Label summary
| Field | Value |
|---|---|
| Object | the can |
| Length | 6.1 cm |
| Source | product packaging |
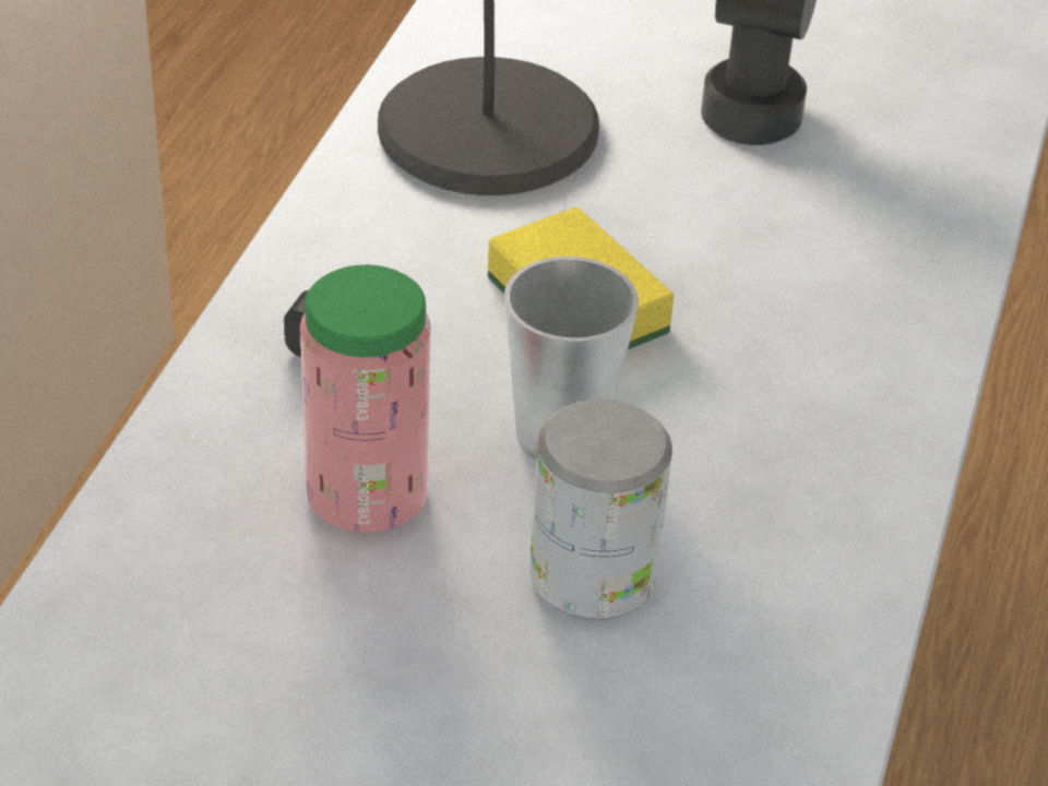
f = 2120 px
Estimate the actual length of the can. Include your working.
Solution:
Actual span: about 6.1 cm, as given
No estimate is needed, so the answer is 6.1 cm.
